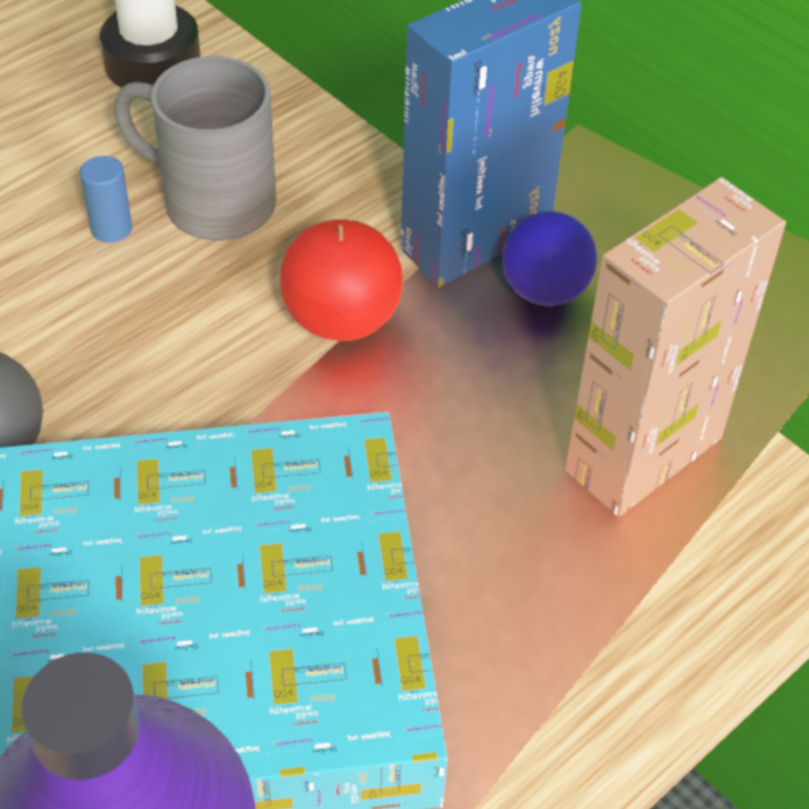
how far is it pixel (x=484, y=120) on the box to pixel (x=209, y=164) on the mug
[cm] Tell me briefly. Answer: Straight line: 17.3 centimeters.
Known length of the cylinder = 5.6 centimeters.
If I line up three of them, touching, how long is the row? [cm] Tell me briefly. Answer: It works out to 16.8 centimeters.
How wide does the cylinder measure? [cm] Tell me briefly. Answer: 2.7 centimeters wide.
